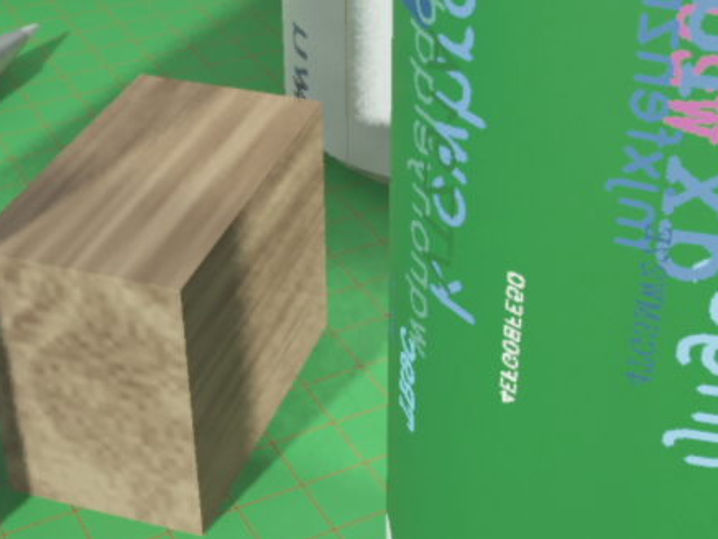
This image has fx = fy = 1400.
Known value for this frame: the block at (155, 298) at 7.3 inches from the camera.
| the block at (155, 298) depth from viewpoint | 7.3 inches |
